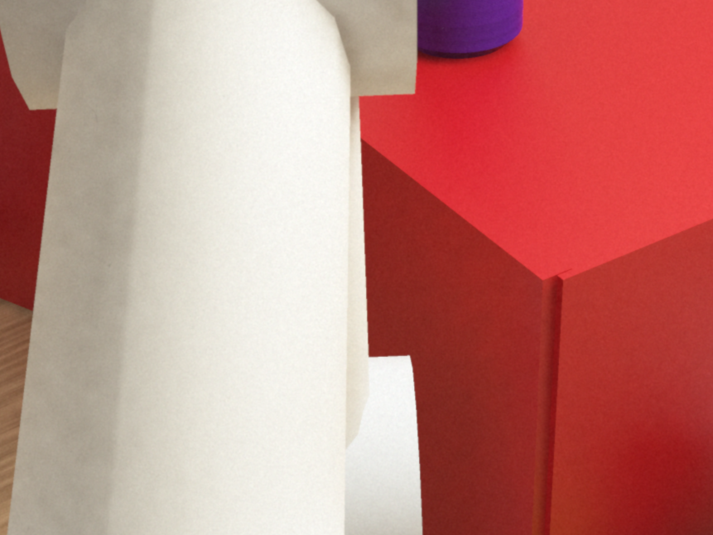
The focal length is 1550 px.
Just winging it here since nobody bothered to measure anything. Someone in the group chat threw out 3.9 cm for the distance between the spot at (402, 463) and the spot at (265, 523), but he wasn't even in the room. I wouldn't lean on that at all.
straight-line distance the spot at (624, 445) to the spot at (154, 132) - 32.6 cm
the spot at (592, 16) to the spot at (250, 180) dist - 40.9 cm
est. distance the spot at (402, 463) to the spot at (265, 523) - 20.9 cm
